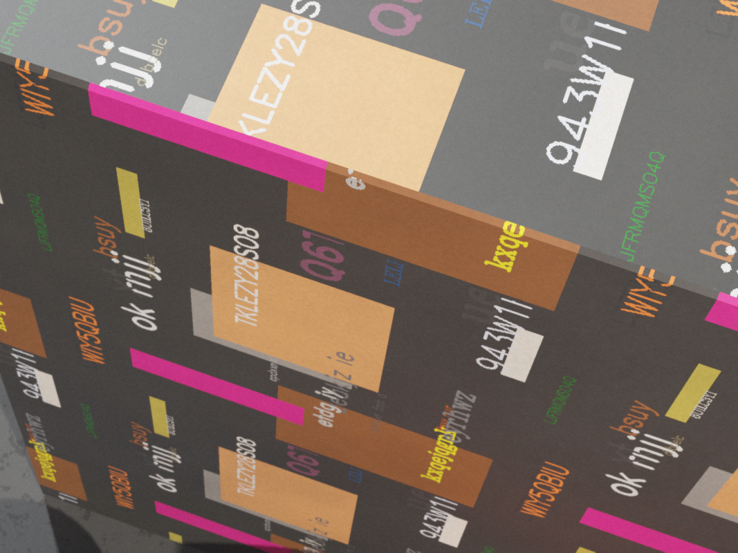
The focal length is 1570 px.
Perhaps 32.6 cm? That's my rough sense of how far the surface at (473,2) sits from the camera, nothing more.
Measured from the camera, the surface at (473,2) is 22.2 cm away.
